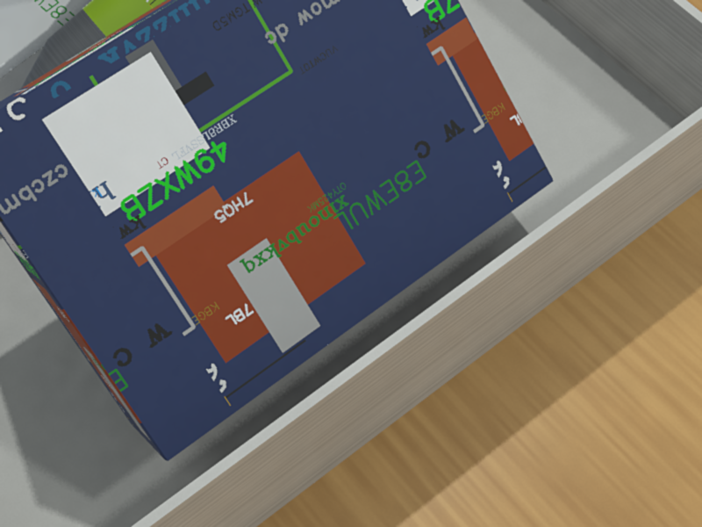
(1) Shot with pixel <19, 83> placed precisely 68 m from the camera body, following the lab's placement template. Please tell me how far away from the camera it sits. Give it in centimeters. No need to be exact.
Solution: I think there's been a mix-up: it looks like 68 cm, not 68 m.
